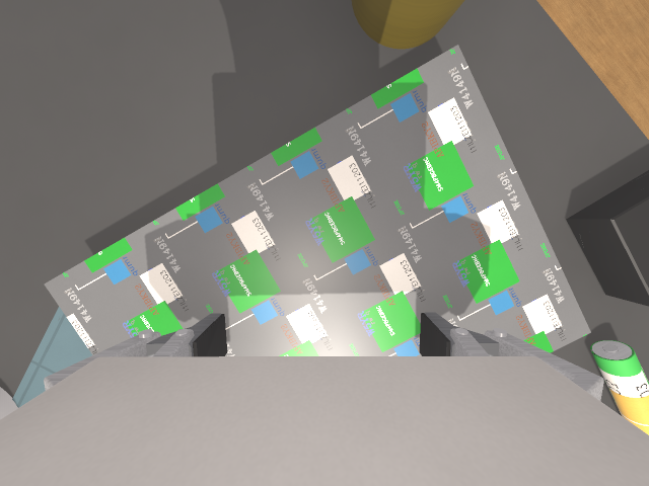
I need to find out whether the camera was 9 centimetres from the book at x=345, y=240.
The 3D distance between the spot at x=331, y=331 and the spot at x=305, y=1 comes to 18.9 centimetres.
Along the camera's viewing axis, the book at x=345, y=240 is 12.3 centimetres out.
